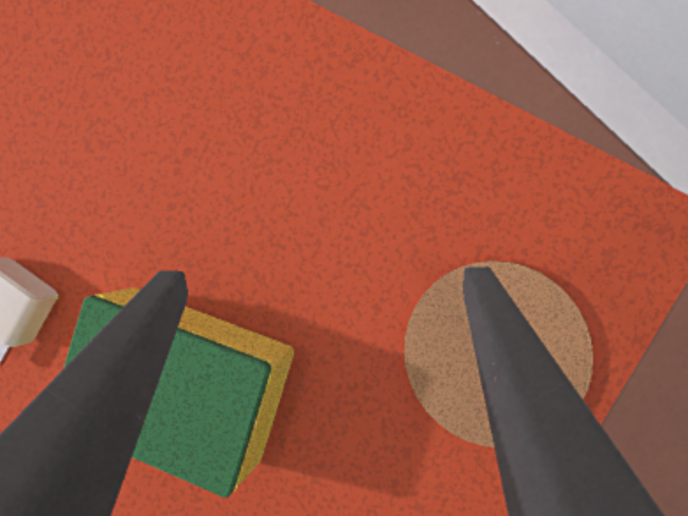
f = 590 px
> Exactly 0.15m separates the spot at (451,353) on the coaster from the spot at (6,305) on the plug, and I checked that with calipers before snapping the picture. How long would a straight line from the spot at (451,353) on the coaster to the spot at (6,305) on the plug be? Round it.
0.15m
